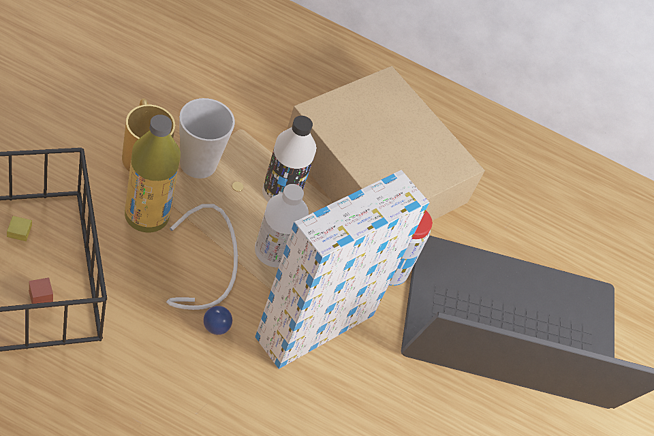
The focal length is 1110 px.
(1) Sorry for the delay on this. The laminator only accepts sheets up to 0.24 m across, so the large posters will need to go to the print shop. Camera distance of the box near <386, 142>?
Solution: about 1.8 m
